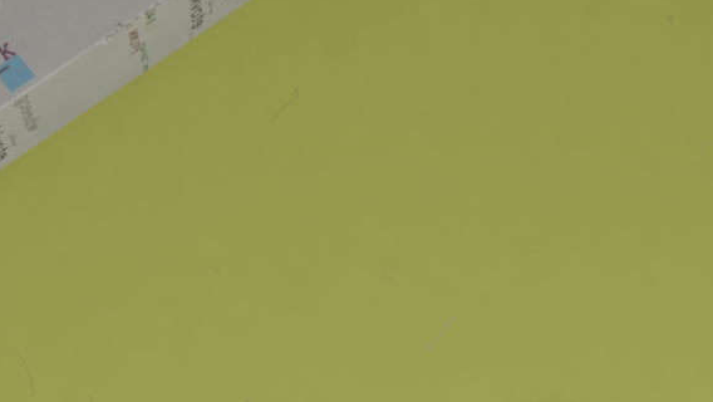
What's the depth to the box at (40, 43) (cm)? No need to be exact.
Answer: 50 cm
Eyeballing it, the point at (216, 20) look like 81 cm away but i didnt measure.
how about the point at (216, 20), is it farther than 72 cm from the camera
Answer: no
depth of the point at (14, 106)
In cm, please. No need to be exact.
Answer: 50 cm
